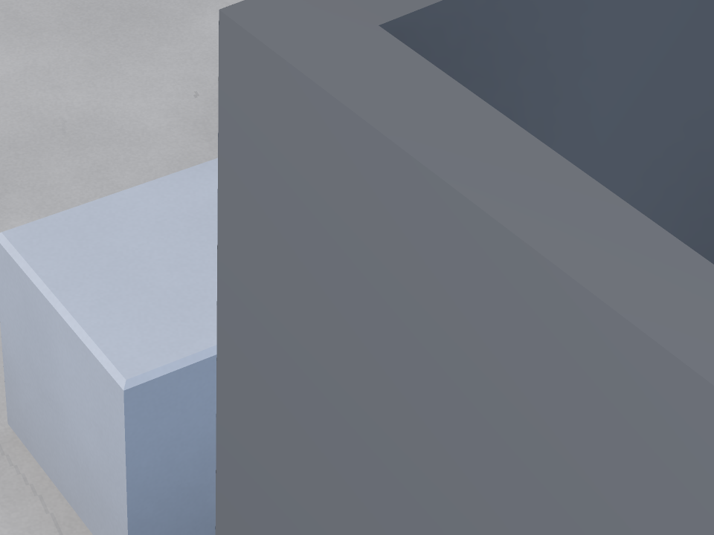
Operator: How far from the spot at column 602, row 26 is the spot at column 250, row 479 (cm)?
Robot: 7.5 centimetres
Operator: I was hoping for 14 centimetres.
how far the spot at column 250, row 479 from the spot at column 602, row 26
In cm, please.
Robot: 7.5 centimetres
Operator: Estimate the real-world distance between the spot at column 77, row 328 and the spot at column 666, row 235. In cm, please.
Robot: 18.7 centimetres
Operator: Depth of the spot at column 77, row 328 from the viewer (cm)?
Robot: 39 centimetres
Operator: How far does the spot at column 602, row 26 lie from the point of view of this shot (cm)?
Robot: 27.8 centimetres
